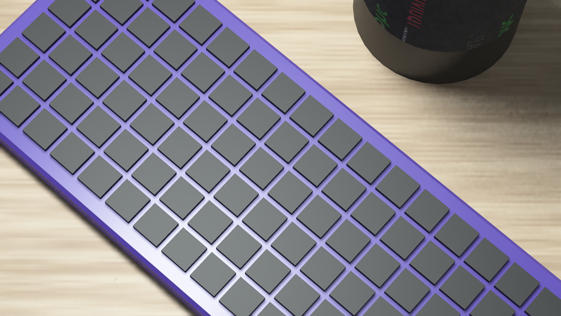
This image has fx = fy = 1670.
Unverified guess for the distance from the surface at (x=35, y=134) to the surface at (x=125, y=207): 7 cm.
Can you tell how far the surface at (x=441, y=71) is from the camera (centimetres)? Looks like 85 cm.
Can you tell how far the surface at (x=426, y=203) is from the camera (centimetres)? I'd say 83 cm.
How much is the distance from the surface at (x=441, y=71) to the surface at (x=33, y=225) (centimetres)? Looks like 22 cm.
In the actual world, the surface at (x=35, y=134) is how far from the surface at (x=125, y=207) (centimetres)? 6 cm or so.
